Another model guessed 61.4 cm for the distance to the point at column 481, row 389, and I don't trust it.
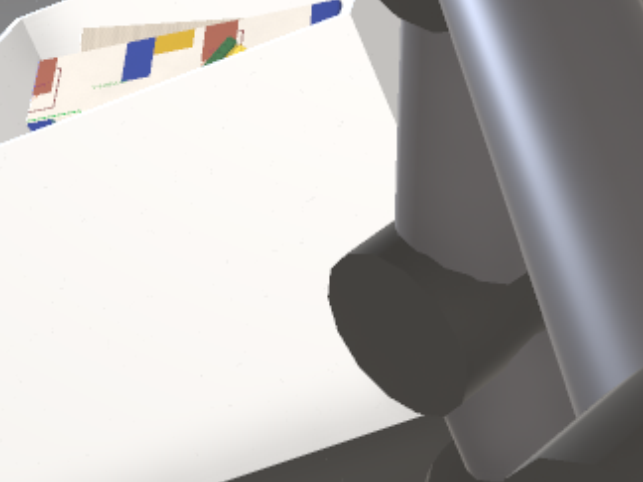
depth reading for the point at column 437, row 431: 103.1 cm
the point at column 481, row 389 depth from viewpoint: 85.2 cm
